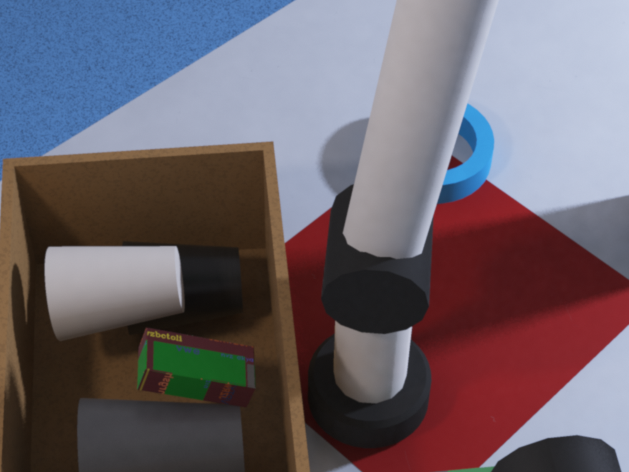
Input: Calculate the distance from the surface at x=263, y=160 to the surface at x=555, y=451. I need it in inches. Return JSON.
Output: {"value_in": 17.4}
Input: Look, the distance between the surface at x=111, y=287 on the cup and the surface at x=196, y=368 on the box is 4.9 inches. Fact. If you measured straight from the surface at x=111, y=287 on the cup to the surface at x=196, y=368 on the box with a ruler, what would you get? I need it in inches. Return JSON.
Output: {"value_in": 4.9}
